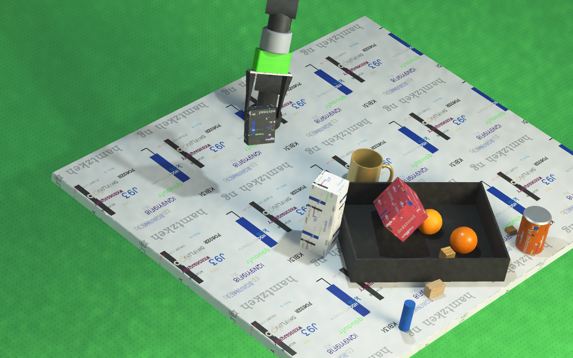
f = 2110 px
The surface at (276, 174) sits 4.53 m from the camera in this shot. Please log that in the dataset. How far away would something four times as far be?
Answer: 18.12 m
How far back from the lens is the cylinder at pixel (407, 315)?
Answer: 4.17 m
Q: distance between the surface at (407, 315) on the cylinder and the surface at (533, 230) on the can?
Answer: 0.39 m
